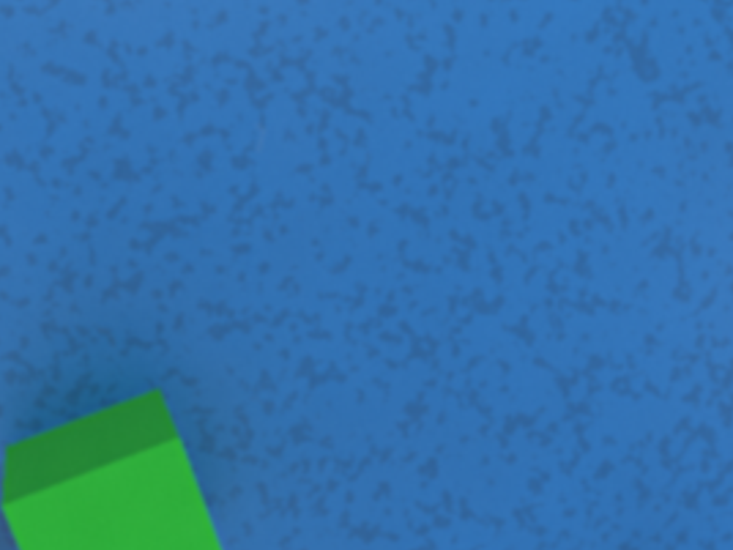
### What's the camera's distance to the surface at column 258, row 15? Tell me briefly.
0.234 m or so.

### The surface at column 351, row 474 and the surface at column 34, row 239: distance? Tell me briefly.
They're about 0.087 m apart.

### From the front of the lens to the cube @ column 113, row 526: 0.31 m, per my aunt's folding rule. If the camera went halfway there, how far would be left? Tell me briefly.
That would be 0.155 m.

